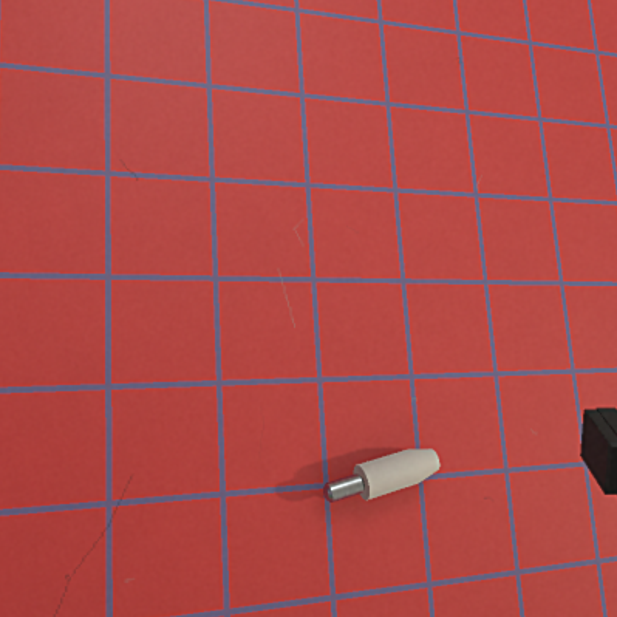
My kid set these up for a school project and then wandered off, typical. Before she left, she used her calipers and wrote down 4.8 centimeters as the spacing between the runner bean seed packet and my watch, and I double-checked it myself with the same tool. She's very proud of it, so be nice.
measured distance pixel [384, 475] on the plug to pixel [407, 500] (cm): 1.7
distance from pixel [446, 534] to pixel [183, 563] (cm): 7.7
